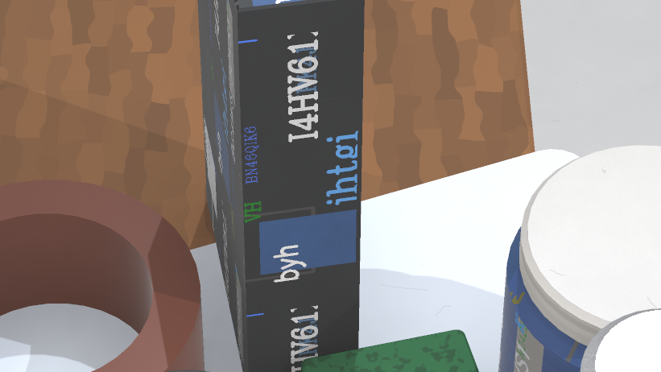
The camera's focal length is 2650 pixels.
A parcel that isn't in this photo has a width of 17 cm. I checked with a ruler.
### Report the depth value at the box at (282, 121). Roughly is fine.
Its depth is about 82 cm.

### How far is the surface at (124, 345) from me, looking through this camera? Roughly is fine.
About 94 cm.

